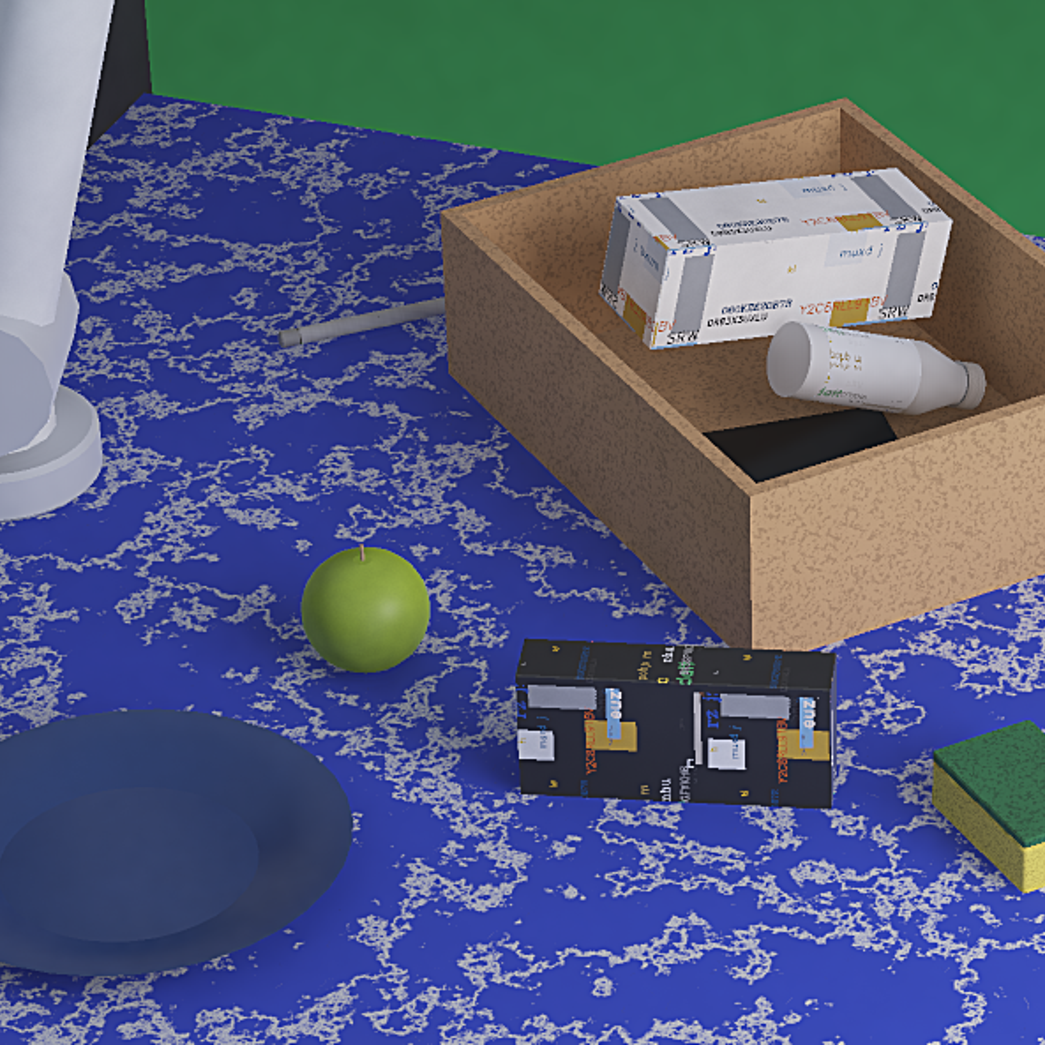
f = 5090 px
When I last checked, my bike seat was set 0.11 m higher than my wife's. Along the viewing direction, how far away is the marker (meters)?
Roughly 3.36 m
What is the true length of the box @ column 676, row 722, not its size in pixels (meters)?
Roughly 0.18 m
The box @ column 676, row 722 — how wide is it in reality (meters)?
Roughly 0.09 m
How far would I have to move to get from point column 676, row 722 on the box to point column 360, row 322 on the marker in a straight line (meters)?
Roughly 0.58 m
